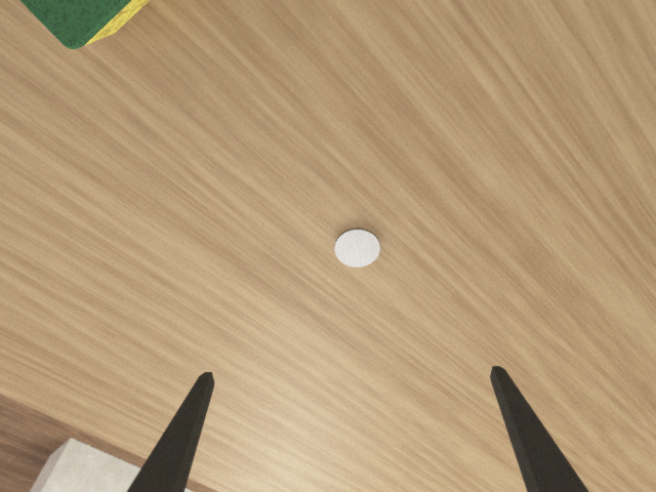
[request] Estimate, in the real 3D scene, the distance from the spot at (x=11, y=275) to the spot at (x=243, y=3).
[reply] Measured point to point, the spot at (x=11, y=275) and the spot at (x=243, y=3) are 190mm apart.
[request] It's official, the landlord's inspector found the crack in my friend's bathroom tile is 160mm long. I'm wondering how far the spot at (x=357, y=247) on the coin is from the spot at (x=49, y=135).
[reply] Measured point to point, the spot at (x=357, y=247) on the coin and the spot at (x=49, y=135) are 147mm apart.
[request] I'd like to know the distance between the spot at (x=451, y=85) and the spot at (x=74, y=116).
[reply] Straight-line distance, the spot at (x=451, y=85) to the spot at (x=74, y=116): 160mm.
